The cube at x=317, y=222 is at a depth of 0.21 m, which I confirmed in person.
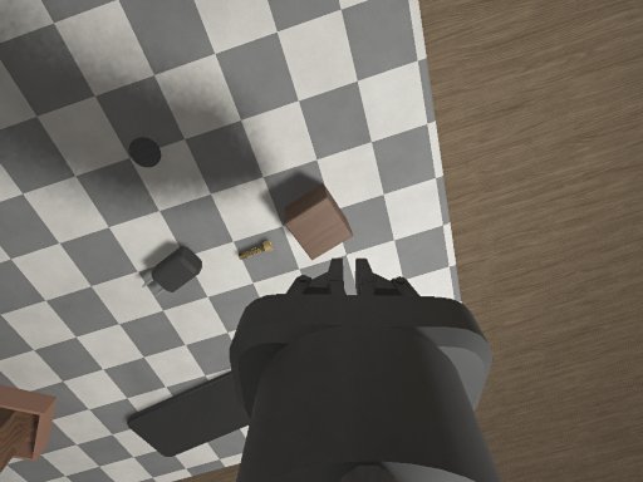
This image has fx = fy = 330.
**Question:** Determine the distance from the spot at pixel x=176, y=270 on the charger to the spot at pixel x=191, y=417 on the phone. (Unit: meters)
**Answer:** 0.168

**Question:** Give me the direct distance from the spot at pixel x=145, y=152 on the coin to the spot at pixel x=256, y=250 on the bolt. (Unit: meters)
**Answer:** 0.097

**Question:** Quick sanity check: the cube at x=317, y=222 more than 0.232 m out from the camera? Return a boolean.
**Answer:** False

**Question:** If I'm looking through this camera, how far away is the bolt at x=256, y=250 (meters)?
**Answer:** 0.245

